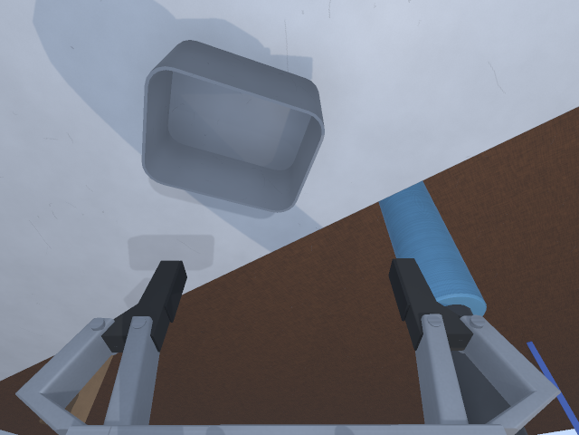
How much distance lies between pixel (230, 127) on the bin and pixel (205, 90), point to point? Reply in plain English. Taking depth into account, pixel (230, 127) on the bin and pixel (205, 90) are 3.6 cm apart.
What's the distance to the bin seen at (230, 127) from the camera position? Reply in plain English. The depth of the bin seen at (230, 127) is 28.7 cm.
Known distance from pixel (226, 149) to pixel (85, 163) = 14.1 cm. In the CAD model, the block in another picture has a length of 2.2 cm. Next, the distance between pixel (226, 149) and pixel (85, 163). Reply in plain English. A string stretched from pixel (226, 149) to pixel (85, 163) would measure 14.1 cm.
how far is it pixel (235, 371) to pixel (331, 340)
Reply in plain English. The vector from pixel (235, 371) to pixel (331, 340) has a length of 79.9 cm.
